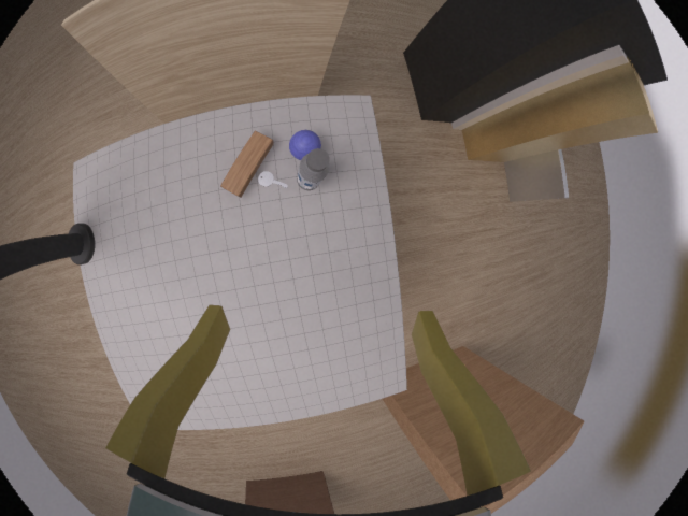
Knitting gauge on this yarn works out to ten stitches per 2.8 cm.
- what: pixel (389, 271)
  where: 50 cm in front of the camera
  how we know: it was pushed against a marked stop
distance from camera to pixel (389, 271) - 50 cm
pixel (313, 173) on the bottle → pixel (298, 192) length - 11.3 cm
